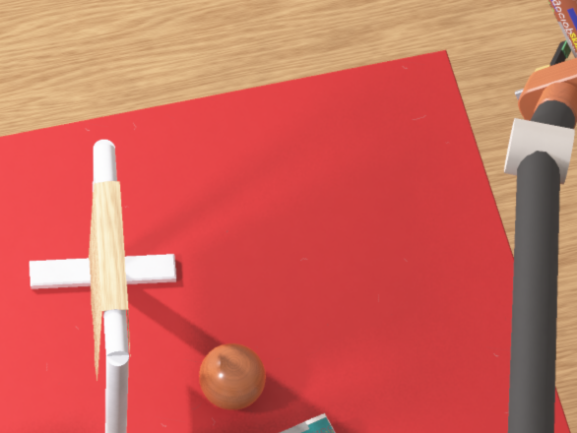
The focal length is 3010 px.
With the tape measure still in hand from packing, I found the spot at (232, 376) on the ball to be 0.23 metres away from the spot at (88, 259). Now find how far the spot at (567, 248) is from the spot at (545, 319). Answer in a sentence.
In the real scene, the spot at (545, 319) and the spot at (567, 248) are separated by 1.55 metres, point to point.
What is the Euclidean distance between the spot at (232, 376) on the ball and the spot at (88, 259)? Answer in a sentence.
The spot at (232, 376) on the ball and the spot at (88, 259) are 0.23 metres apart.
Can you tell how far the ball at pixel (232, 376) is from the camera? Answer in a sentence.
The camera depth at the ball at pixel (232, 376) is 3.14 metres.
